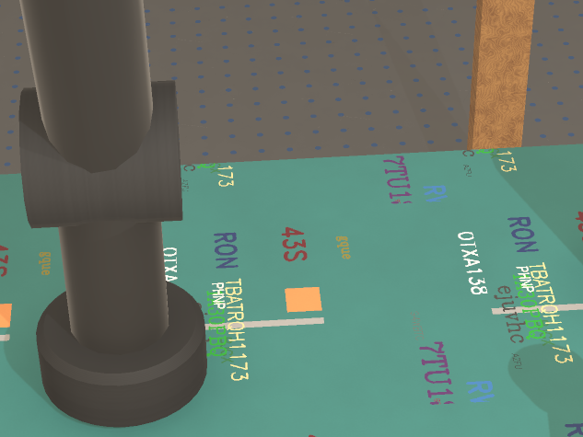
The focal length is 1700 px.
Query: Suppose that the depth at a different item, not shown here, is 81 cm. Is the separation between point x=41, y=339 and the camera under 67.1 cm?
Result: No
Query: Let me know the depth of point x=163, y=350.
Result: 79.9 cm
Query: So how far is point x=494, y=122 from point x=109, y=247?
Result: 136 cm
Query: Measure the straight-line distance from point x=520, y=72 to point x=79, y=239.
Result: 133.4 cm
